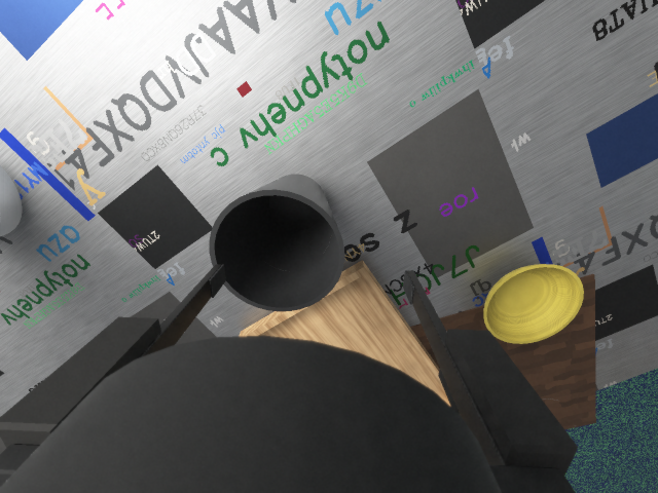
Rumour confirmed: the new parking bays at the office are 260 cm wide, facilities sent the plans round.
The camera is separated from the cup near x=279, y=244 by 24.3 cm.
